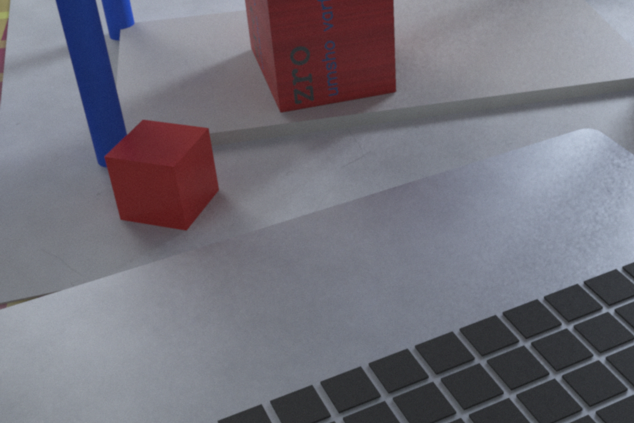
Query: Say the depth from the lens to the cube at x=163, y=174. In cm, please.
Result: Roughly 40.1 cm.
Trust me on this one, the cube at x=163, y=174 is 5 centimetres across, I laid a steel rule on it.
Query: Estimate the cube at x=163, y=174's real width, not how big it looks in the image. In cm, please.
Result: 5 cm wide.
